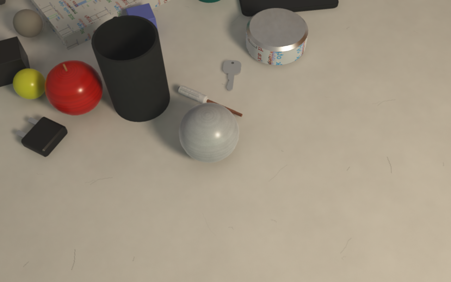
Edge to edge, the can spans 83 mm.
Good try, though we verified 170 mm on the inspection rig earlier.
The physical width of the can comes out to 170 mm.
